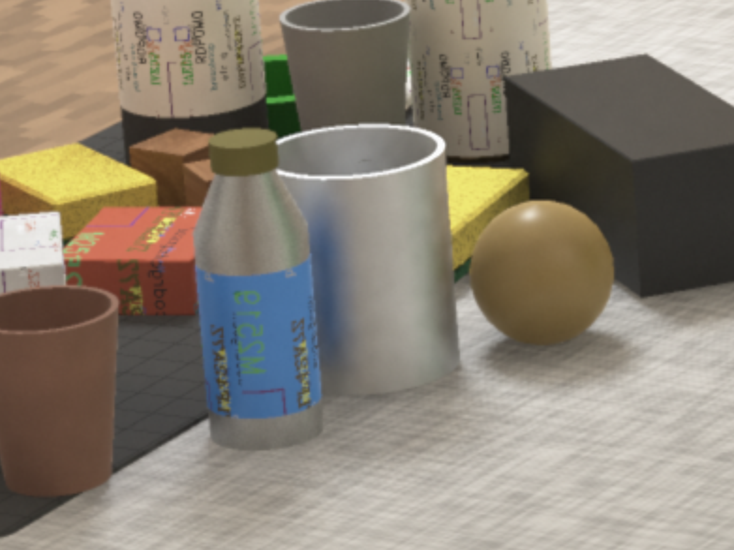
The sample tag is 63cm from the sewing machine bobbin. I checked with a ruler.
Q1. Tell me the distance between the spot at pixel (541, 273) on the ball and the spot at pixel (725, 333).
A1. ~10cm

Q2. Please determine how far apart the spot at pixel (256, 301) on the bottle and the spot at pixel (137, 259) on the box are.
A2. ~21cm

